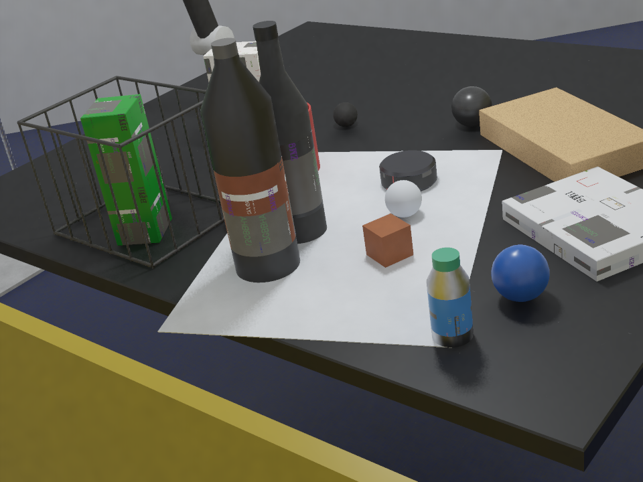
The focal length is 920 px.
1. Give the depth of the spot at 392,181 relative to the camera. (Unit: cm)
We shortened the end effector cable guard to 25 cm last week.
135 cm.
